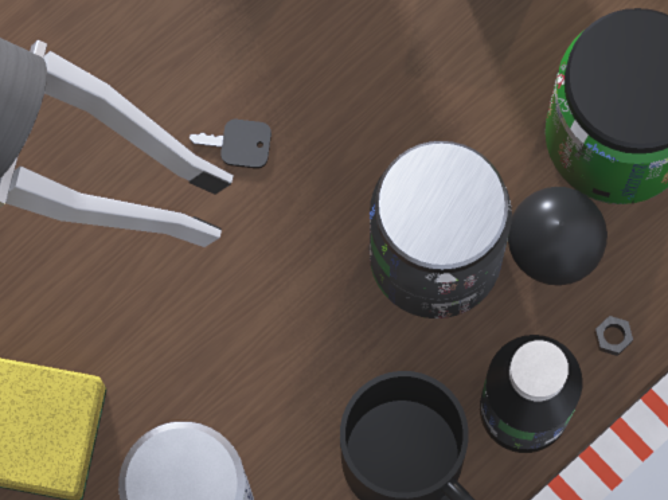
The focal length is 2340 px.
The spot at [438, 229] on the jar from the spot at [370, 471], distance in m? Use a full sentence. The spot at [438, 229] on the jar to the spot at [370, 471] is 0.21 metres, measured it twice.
The 3D distance between the spot at [438, 229] on the jar and the spot at [370, 471] comes to 0.21 metres.
